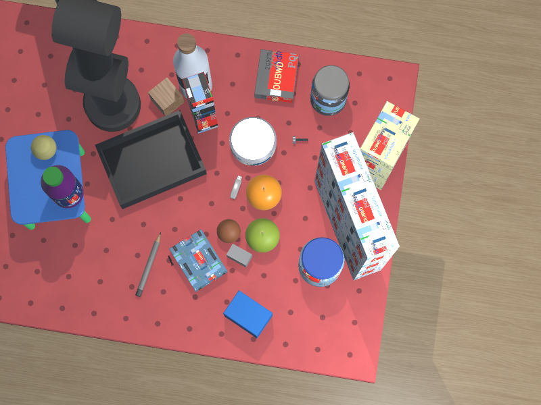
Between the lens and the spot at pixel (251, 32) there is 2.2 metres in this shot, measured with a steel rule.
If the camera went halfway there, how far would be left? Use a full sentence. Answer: That would be 1.1 metres.
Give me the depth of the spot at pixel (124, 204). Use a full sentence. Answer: In camera coordinates, the spot at pixel (124, 204) has a depth of 1.44 metres.
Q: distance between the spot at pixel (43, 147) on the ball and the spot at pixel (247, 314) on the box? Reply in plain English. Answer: Straight-line distance, the spot at pixel (43, 147) on the ball to the spot at pixel (247, 314) on the box: 0.35 metres.
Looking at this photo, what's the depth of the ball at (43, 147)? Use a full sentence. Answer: Seen from the camera, the ball at (43, 147) lies at a depth of 1.36 metres.
